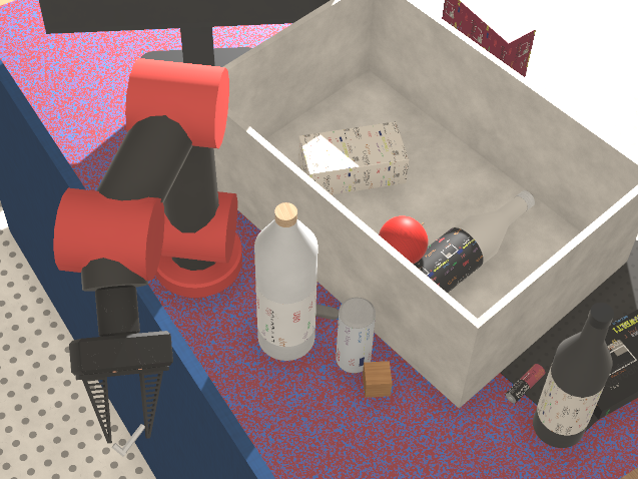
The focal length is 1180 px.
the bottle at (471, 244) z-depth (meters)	1.83
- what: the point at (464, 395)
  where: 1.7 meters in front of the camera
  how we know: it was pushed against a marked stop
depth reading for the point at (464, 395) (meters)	1.7
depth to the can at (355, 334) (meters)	1.67
